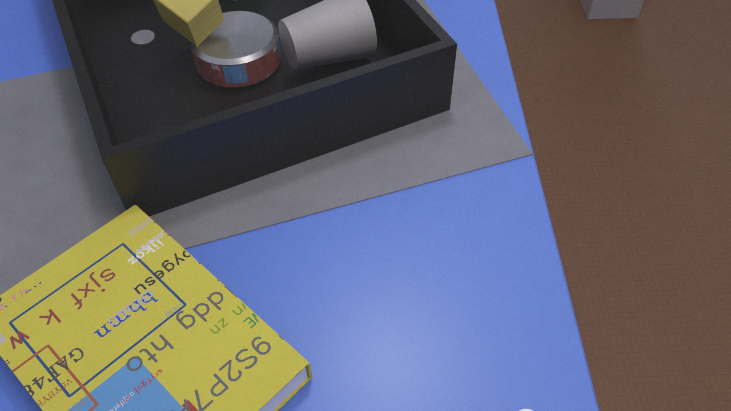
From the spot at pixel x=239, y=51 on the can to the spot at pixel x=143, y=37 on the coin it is 14 cm.
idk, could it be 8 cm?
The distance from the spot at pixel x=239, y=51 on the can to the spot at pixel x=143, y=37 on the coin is 14 cm.
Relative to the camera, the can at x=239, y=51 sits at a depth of 61 cm.
